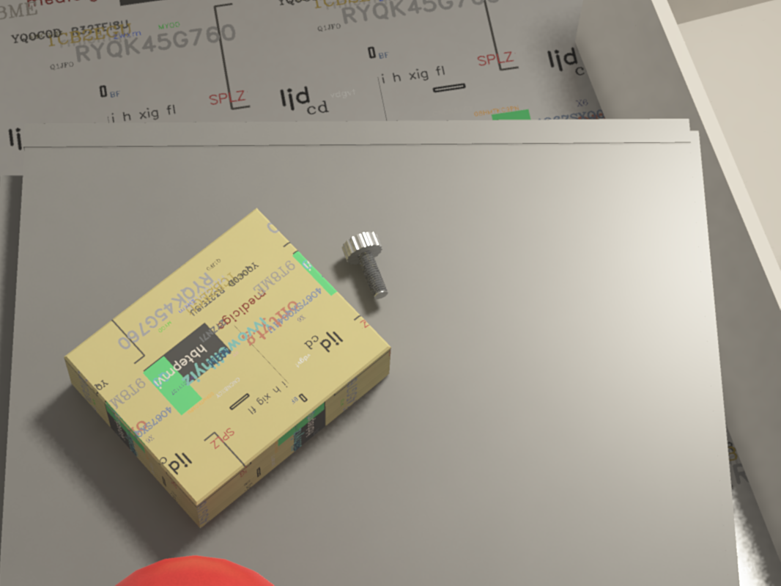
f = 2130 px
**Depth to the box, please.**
30.2 inches

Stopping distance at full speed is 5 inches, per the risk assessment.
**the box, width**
3.7 inches

